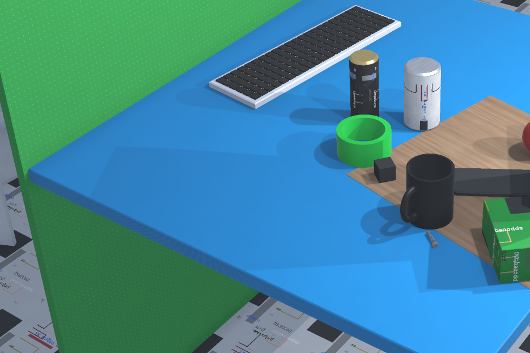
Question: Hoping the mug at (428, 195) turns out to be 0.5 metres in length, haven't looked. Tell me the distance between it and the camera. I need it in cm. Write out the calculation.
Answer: Actual size ≈ 12.1 cm
Edge pixels: (426, 229), (428, 153)
Apparent size = √((428 - 426)² + (229 - 153)²) = 76 px
Focal length ≈ 1060 px
Depth = focal length · actual size / apparent size = 1060 · 12.1 / 76 = 168.8 cm
